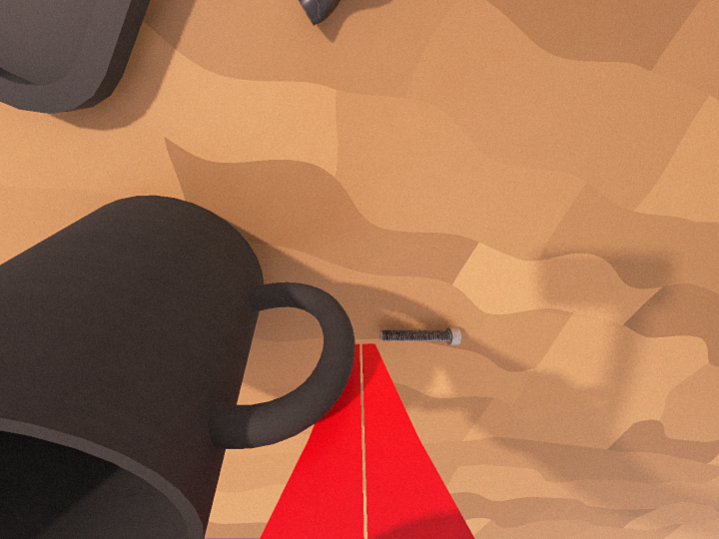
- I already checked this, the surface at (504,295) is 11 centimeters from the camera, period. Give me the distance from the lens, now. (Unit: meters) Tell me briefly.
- Depth: 0.11m.
